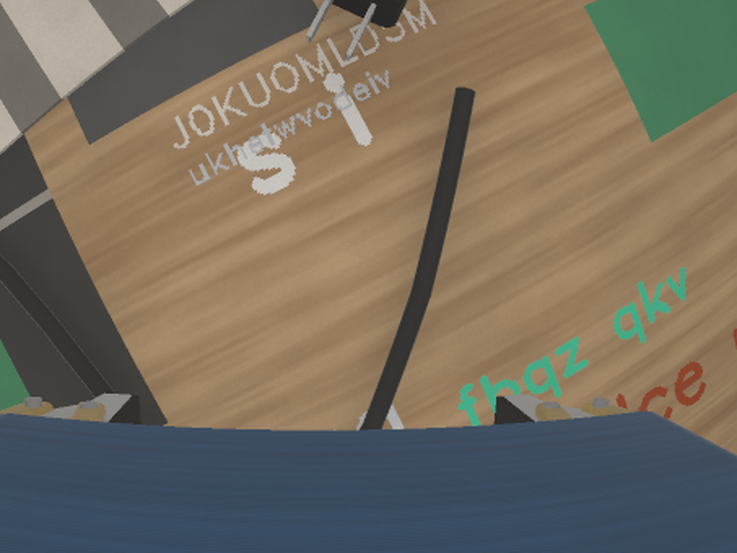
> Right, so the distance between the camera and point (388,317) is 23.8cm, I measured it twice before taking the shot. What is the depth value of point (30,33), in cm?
~20.4cm
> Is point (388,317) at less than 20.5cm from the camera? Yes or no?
No
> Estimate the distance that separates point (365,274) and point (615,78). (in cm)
~15cm
